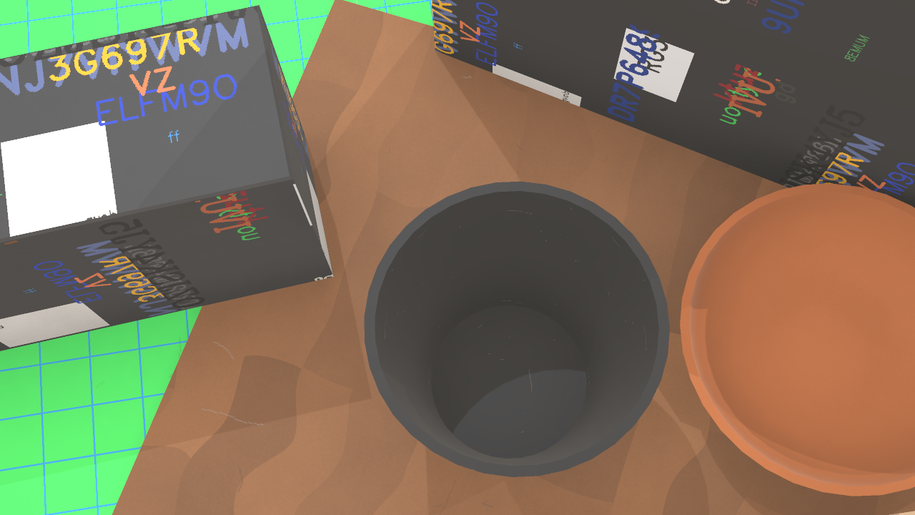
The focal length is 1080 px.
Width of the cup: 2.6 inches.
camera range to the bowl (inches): 11.5
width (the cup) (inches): 2.6
